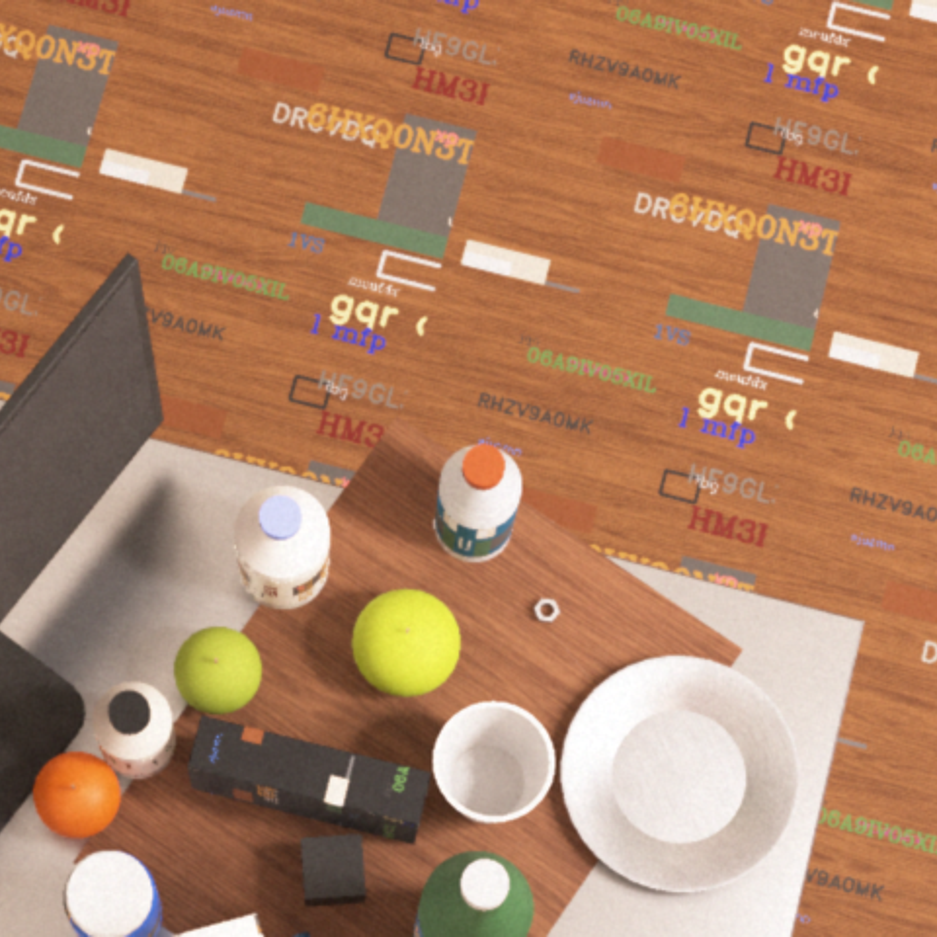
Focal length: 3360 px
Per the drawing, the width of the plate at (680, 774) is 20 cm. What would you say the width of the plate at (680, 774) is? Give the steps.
Real size: about 20.0 cm (from the question)
No estimate is needed, so the answer is 20.0 cm.
